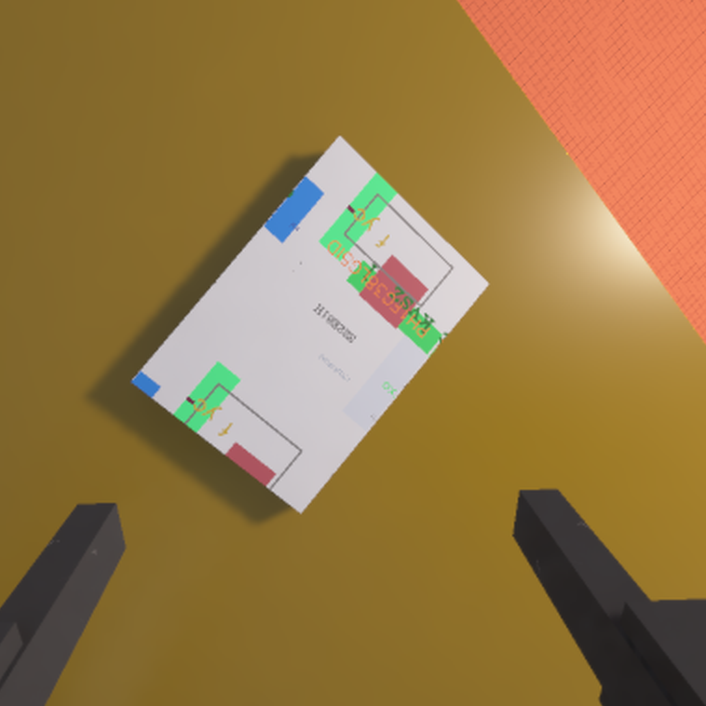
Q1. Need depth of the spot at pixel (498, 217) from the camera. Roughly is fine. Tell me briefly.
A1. I'd say 0.45 m.

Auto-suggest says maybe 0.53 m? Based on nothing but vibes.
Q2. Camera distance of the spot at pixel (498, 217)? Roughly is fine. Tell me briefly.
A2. Somewhere near 0.45 m.

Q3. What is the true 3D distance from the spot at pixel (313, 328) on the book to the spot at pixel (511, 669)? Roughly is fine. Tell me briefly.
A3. About 0.36 m apart.

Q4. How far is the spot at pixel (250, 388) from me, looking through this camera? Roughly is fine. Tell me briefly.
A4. 0.37 m from the camera.

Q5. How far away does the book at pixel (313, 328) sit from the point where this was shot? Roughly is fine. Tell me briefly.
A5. The camera is 0.38 m from the book at pixel (313, 328).

